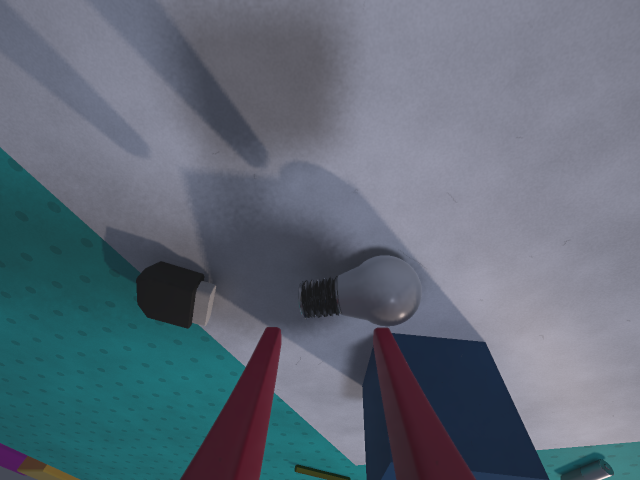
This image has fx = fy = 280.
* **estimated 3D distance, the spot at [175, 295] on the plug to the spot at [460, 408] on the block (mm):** 138
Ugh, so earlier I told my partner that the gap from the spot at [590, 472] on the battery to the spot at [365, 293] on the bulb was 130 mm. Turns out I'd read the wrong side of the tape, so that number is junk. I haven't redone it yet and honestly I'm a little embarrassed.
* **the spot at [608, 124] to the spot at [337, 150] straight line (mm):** 85
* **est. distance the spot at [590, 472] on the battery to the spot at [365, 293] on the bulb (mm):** 292
